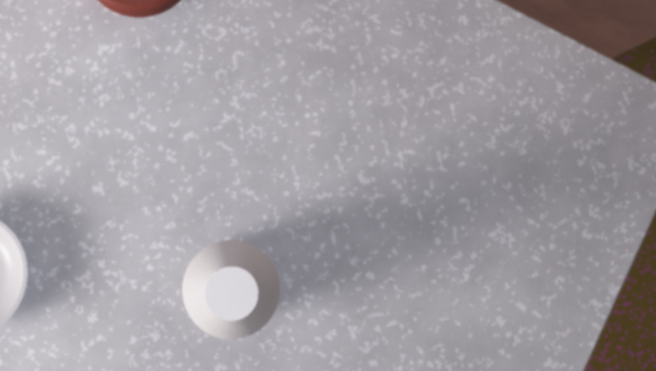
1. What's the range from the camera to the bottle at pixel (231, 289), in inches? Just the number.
16.4
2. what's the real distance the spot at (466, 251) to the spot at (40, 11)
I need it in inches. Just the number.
14.9
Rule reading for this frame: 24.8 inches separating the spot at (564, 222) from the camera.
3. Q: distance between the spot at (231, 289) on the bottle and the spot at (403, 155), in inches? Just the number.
9
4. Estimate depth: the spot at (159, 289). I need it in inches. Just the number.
22.9
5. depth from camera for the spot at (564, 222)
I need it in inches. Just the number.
24.8
